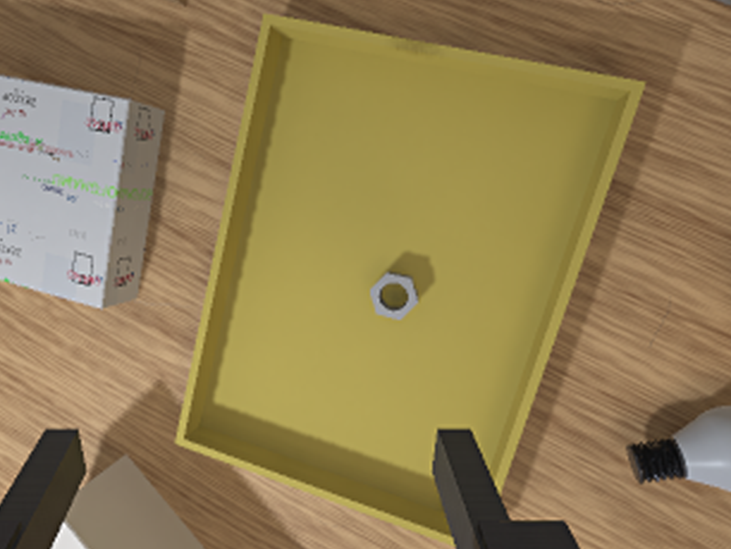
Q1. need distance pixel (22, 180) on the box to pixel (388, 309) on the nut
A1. From pixel (22, 180) on the box to pixel (388, 309) on the nut it is 18.4 centimeters.

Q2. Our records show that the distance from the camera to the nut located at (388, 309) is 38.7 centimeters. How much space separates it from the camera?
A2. Seen from the camera, the nut located at (388, 309) lies at a depth of 38.7 centimeters.

